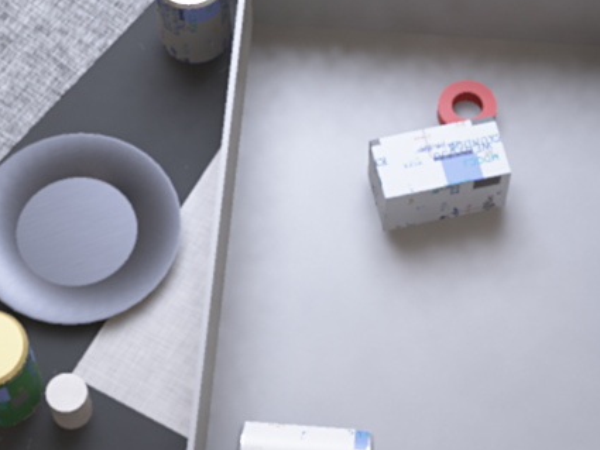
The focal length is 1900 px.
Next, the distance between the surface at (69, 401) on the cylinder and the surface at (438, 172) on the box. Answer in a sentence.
That's roughly 1.3 ft.
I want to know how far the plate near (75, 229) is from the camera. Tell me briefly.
Roughly 6.1 ft.
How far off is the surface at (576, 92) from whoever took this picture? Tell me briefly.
Somewhere near 6.3 ft.
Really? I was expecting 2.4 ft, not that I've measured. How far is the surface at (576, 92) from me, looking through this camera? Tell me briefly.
About 6.3 ft from the camera.
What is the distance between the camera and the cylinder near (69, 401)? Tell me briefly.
About 5.7 ft from the camera.
